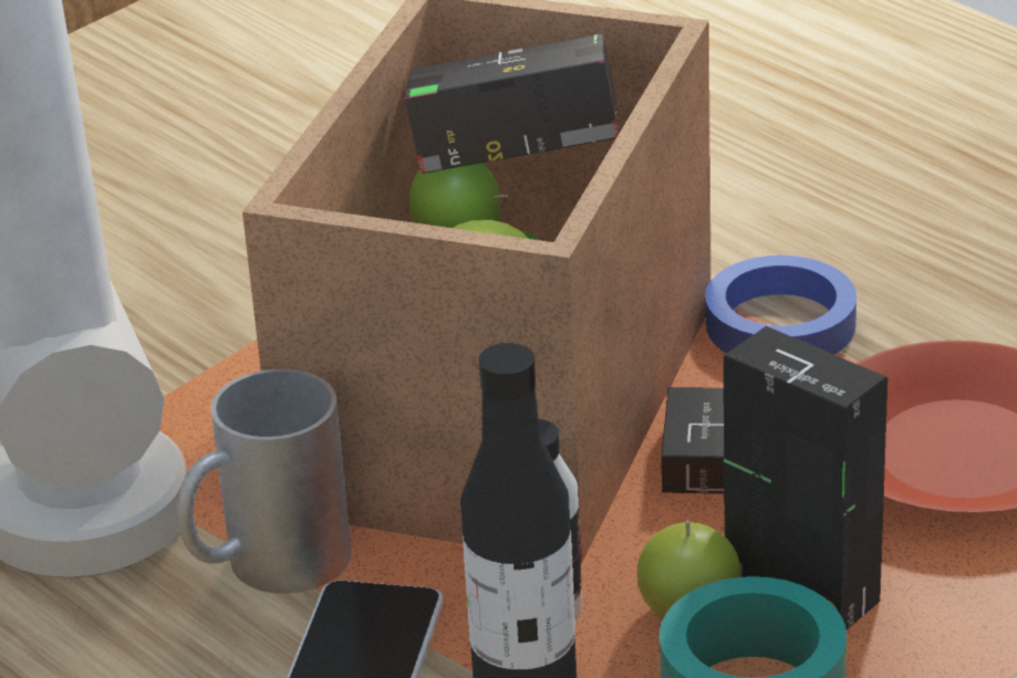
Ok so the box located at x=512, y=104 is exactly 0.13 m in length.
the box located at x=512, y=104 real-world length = 0.13 m
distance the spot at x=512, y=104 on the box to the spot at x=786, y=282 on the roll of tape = 0.29 m
